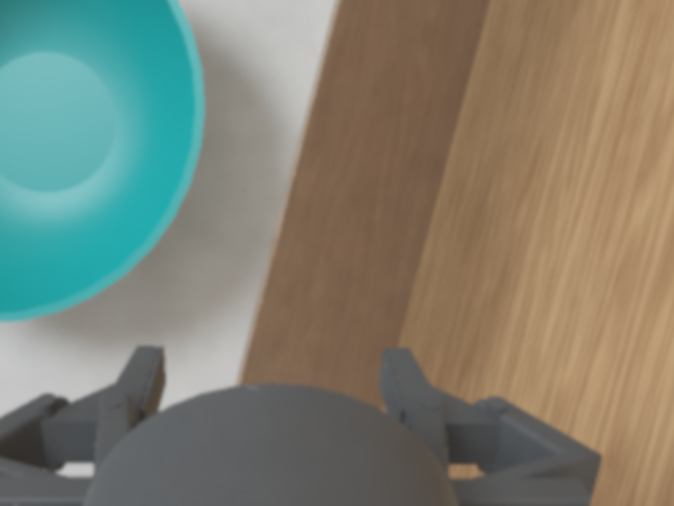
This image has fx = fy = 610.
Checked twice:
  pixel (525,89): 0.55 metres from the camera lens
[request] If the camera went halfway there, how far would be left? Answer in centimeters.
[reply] 27.5
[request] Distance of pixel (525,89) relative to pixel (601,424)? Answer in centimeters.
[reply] 32.9
